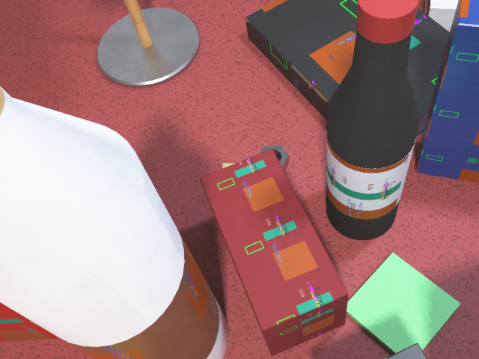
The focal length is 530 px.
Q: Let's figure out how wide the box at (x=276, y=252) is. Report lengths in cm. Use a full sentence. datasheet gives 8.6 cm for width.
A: Edge to edge, the box at (x=276, y=252) spans 8.6cm.
